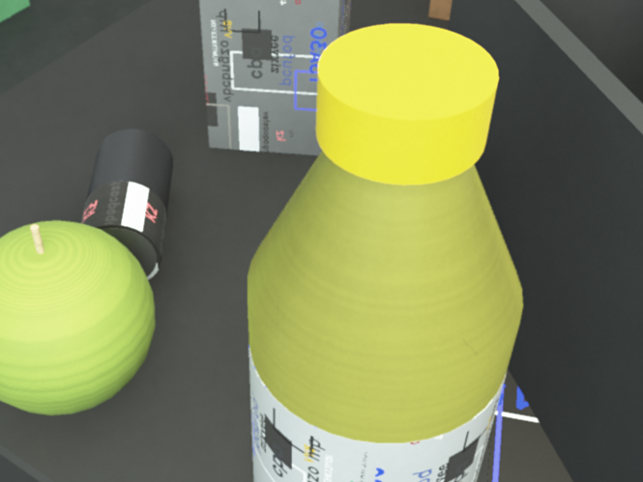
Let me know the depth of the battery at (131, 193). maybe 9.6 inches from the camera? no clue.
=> 13.4 inches
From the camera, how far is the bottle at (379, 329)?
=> 6.4 inches
